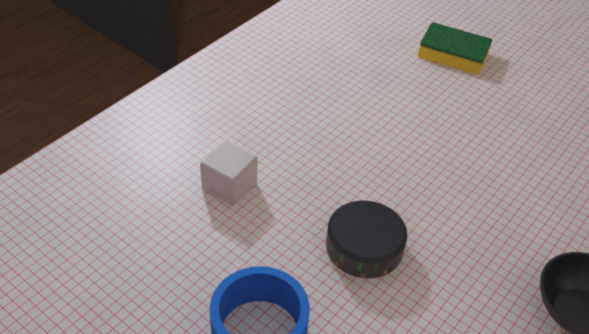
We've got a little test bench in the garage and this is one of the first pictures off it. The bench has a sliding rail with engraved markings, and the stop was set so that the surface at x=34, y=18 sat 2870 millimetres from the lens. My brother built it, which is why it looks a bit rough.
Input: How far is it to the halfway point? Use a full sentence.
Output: It works out to 1435 millimetres.
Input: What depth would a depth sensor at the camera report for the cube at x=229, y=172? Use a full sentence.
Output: The cube at x=229, y=172 sits 966 millimetres from the camera.
